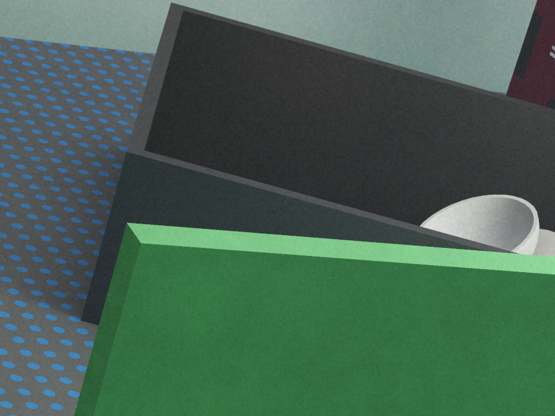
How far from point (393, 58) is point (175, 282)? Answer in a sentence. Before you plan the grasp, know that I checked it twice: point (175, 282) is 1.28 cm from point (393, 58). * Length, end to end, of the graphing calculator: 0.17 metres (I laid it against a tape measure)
Roughly 1.28 metres. The 1.28 cm figure must have the wrong number or unit.
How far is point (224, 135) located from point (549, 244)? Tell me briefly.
roughly 0.27 metres
